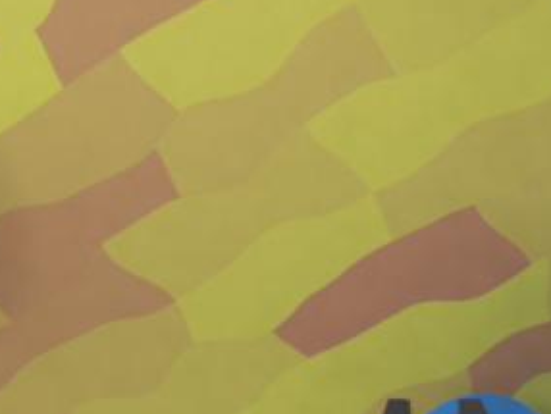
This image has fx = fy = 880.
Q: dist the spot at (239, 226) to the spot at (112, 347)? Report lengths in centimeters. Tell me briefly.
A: They're about 6cm apart.
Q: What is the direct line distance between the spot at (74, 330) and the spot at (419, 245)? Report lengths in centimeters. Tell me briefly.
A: Roughly 11.1cm in a straight line.
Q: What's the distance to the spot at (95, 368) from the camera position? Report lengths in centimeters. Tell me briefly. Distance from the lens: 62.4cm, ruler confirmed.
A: 62.4cm.
